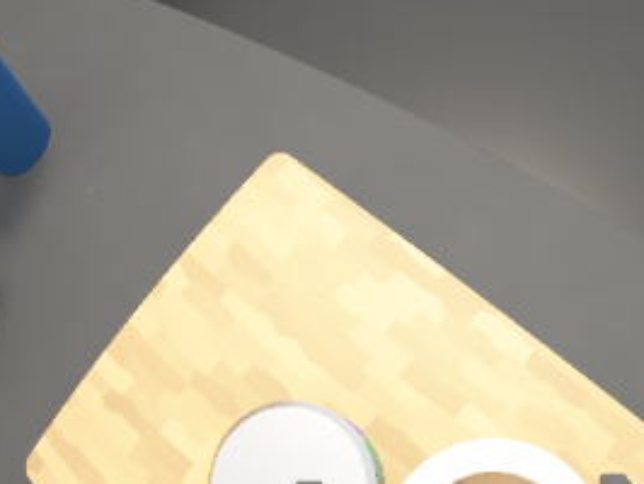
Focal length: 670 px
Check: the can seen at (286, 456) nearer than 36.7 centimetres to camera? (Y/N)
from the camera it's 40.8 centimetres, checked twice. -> N
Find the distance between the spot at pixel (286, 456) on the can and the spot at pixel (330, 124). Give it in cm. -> approx. 27.2 centimetres
